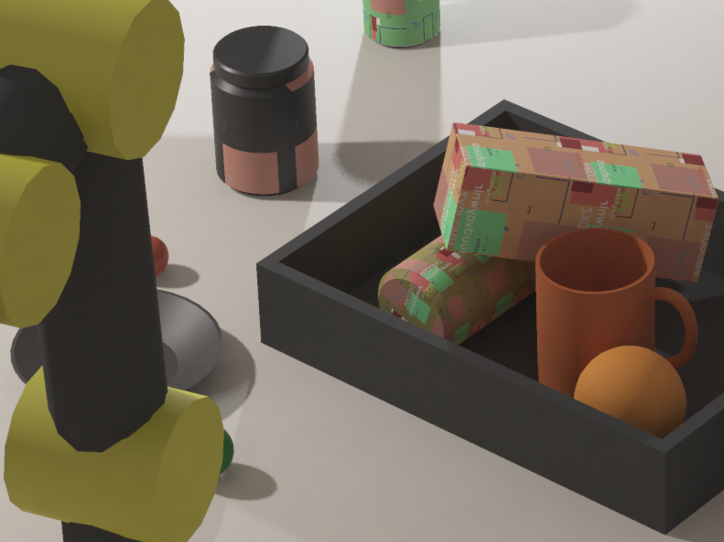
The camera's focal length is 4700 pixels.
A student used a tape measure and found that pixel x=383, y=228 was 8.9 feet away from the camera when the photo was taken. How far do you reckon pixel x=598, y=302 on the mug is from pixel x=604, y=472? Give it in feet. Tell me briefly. Straight line: 0.3 feet.
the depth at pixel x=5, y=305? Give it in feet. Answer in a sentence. The depth is 7 feet.
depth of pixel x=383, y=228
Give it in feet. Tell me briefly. 8.9 feet, as you mentioned.
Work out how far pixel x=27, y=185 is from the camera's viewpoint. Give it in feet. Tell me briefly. 7 feet from the camera.
